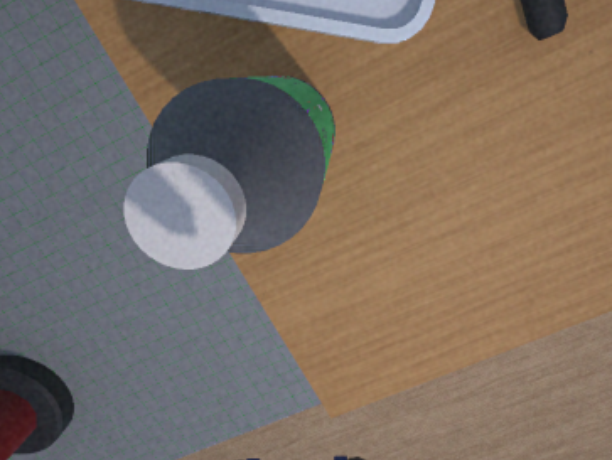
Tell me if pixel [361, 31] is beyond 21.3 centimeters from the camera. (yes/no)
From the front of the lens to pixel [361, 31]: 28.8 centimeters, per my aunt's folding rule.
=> Yes.
